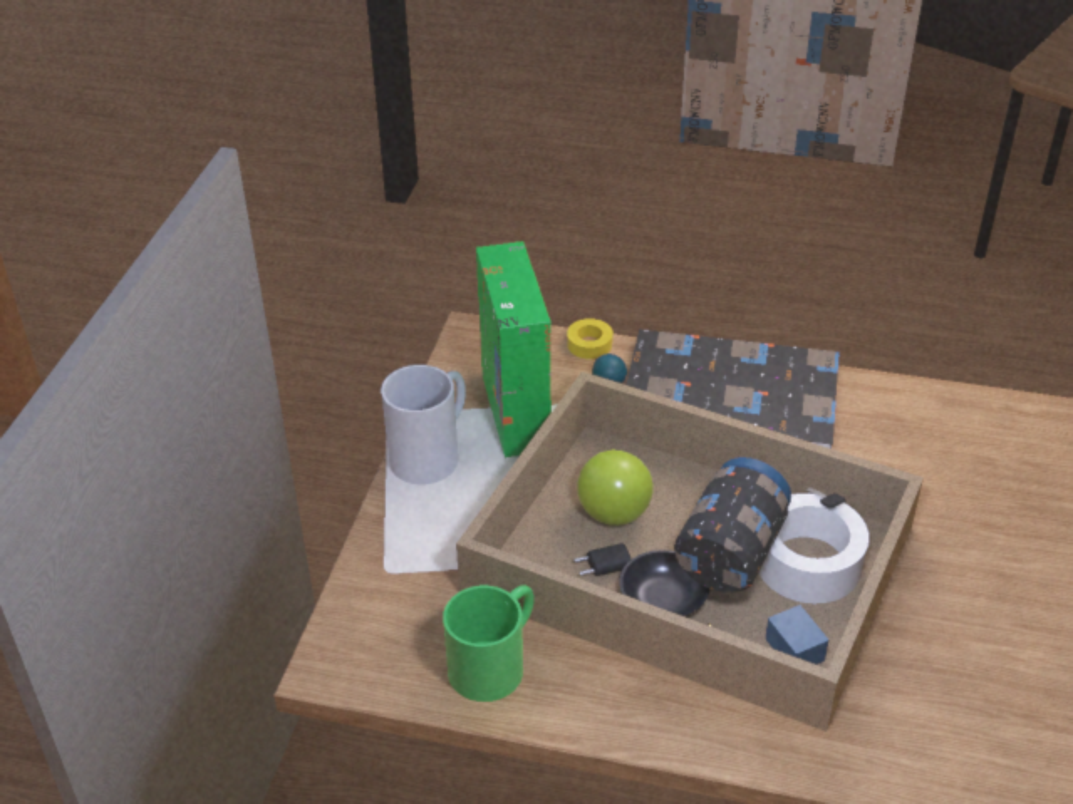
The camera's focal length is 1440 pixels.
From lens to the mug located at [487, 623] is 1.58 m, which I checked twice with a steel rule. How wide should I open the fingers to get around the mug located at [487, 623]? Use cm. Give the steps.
Depth: about 158.0 cm (given)
Opposite edges: (446, 644), (522, 644)
Apparent size = 522 - 446 = 76 px
Real size = depth * apparent size / focal length = 158.0 * 76 / 1440 = 8.3 cm
